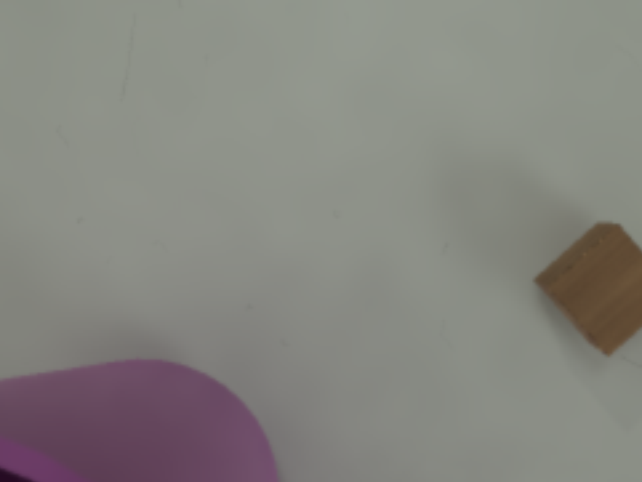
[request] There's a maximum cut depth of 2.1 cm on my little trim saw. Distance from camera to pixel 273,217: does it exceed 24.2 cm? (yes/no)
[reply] no
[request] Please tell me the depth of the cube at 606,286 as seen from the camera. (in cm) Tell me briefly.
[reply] Close to 17.3 cm.
